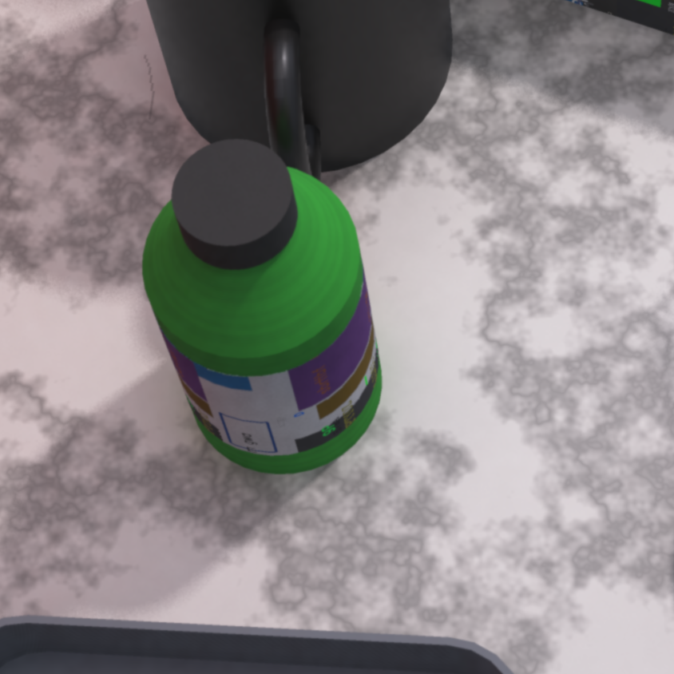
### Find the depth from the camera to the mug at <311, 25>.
58.3 cm

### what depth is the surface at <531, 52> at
66.8 cm

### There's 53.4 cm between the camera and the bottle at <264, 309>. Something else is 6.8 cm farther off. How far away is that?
60.2 cm

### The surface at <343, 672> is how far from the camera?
58.4 cm

